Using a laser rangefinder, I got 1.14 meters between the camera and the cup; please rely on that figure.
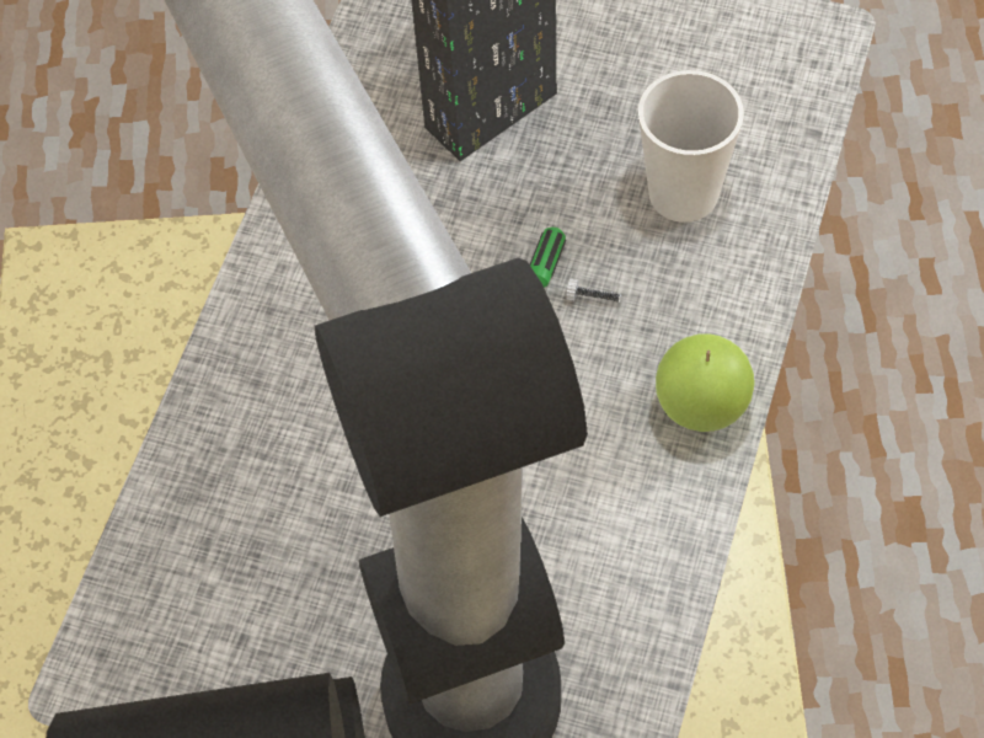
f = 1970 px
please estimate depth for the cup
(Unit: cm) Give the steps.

Depth ≈ 114.0 cm (your figure)
There's nothing to calculate: the depth is 114.0 cm.
